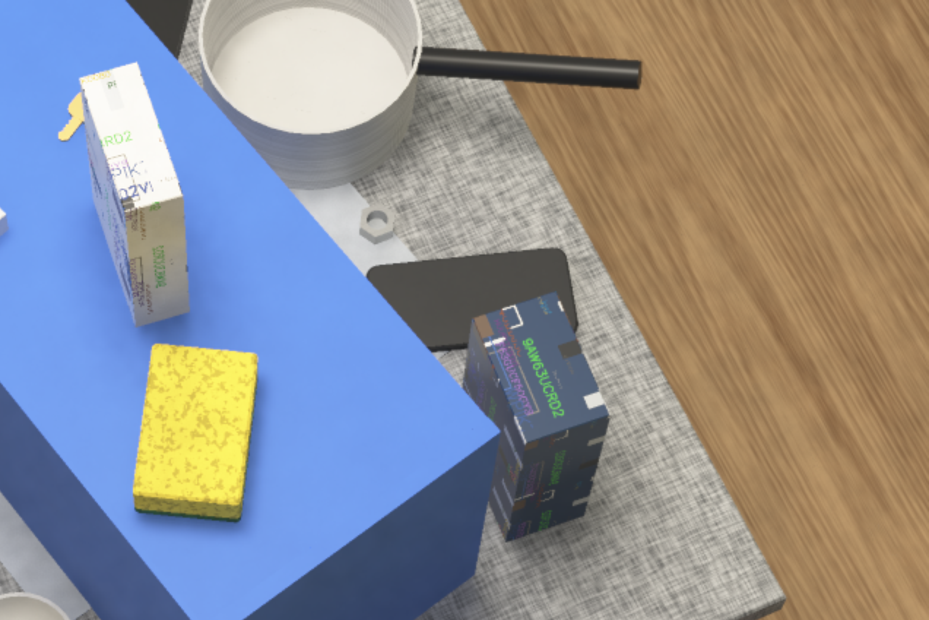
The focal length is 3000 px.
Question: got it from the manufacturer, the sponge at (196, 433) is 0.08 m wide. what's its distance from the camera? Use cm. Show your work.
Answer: Actual size: about 8.0 cm (from the question)
Edges: (141, 426), (250, 439)
Size in the image = sqrt((250 - 141)^2 + (439 - 426)^2) = 110 px
Distance from the camera = focal length * actual size / size in the image = 3000 * 8.0 / 110 = 218.2 cm
